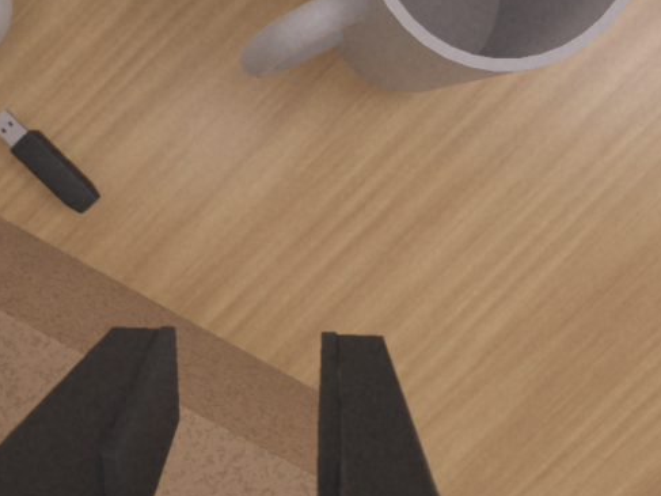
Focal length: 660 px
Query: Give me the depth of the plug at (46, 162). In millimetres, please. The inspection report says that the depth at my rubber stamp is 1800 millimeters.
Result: 242 millimeters
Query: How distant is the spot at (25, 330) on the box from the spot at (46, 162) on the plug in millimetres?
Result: 81 millimeters
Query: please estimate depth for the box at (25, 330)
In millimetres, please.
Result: 186 millimeters
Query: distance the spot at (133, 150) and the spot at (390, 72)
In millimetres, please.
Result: 106 millimeters
